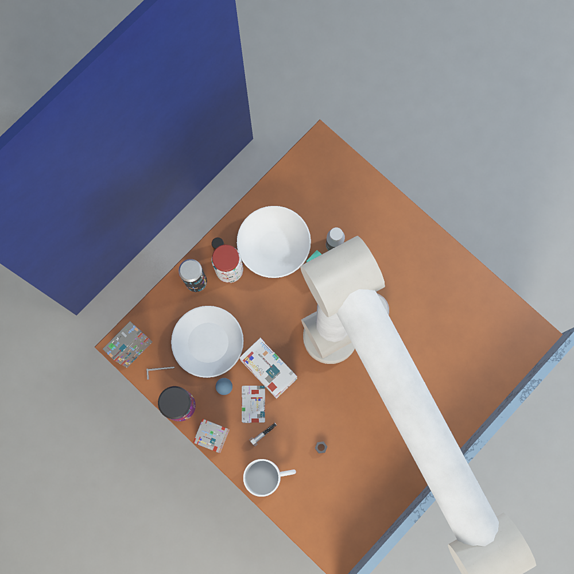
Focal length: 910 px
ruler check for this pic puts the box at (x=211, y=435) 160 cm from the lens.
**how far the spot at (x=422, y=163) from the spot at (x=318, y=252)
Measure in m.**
0.74m

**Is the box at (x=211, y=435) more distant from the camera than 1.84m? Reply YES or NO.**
NO

